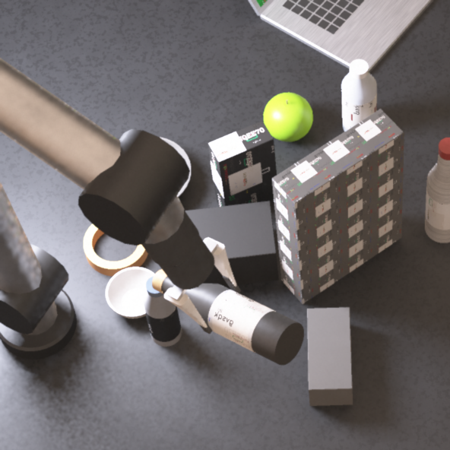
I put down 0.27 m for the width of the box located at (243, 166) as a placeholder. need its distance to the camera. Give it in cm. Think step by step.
Physical size ~ 10.1 cm
Edges: (212, 168), (274, 159)
Apparent size = sqrt((274 - 212)**2 + (168 - 159)**2) = 63 px
Focal length ~ 1660 px
Depth = focal length * physical size / apparent size = 1660 * 10.1 / 63 = 266.1 cm
